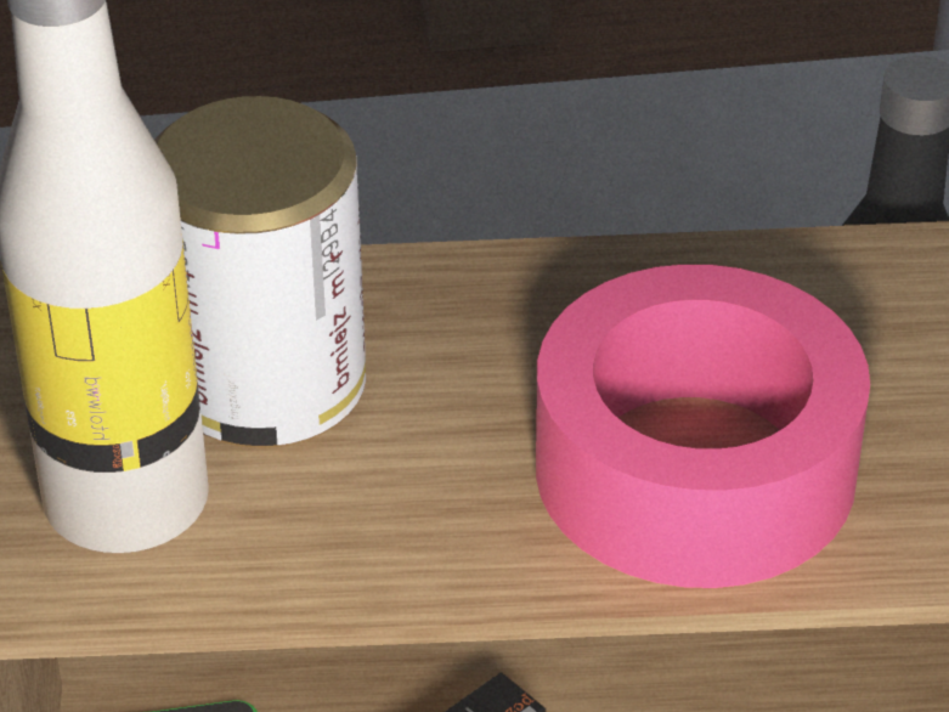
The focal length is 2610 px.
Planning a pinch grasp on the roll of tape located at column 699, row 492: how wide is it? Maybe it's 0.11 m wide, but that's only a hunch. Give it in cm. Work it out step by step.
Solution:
Distance ~ 89.3 cm
Edge pixels: (537, 423), (863, 429)
Size in the image = sqrt((863 - 537)**2 + (429 - 423)**2) = 326 px
Actual size = distance * size in the image / focal length = 89.3 * 326 / 2610 = 11.2 cm
